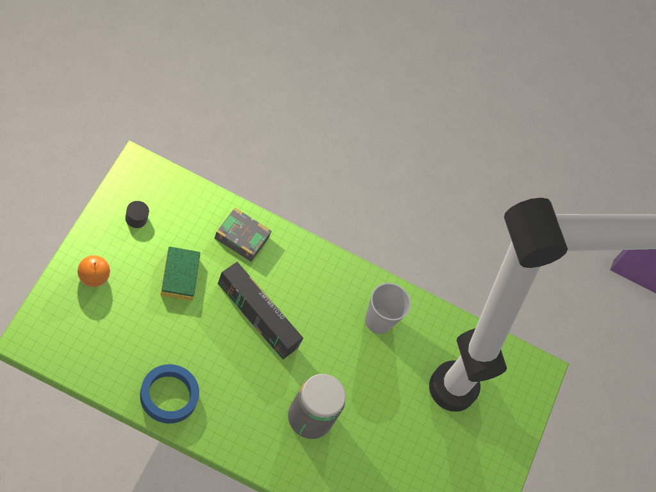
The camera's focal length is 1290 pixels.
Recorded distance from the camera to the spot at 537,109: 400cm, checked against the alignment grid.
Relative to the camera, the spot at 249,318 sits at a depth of 257cm.
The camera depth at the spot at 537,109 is 400cm.
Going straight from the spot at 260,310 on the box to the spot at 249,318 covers 5cm.
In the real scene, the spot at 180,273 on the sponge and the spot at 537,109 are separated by 179cm, point to point.
